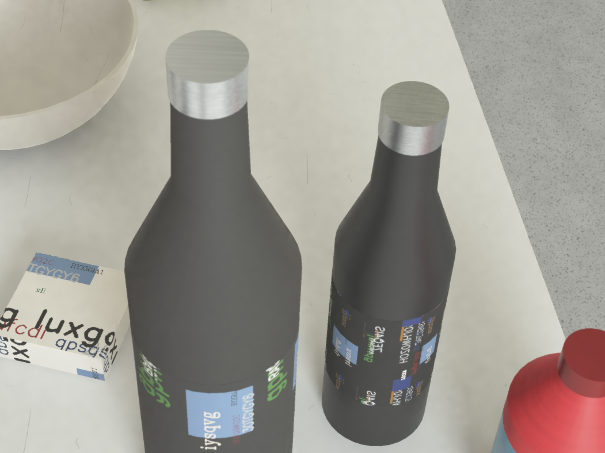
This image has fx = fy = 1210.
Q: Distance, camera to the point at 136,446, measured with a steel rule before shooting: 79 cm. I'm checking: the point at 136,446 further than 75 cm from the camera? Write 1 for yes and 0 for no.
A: 1
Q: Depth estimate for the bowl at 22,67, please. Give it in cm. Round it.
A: 103 cm.
